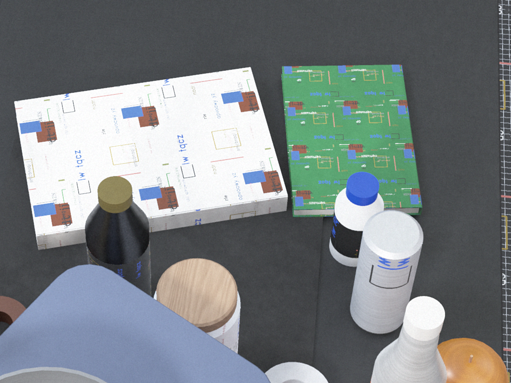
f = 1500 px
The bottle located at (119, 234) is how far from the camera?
Roughly 1.29 m.
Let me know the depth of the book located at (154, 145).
Around 1.5 m.
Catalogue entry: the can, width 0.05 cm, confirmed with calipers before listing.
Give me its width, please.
That 0.05 cm doesn't fit this picture. I'd estimate 0.05 m.
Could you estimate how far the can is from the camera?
1.32 m or so.
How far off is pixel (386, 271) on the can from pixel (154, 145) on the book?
Around 0.3 m, point to point.
